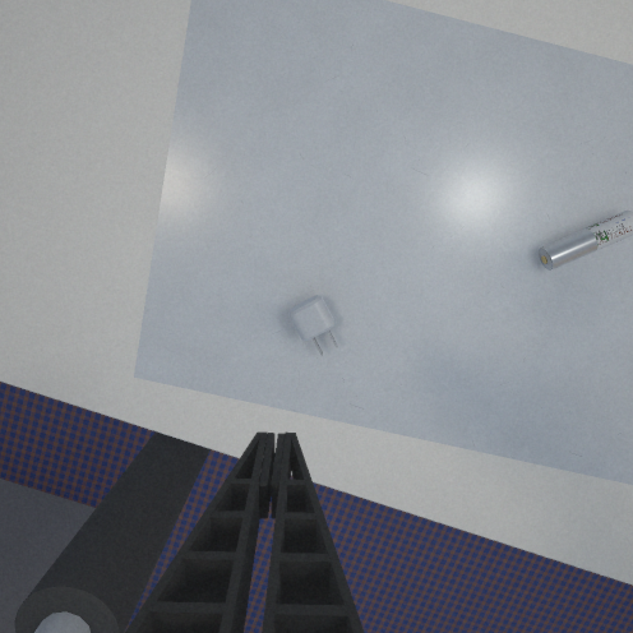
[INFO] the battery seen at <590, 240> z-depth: 31.6cm
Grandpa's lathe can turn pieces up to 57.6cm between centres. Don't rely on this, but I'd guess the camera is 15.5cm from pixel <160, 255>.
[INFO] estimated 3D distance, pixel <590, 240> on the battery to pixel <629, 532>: 26.1cm
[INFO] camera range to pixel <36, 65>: 31cm
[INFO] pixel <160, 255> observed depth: 33.6cm
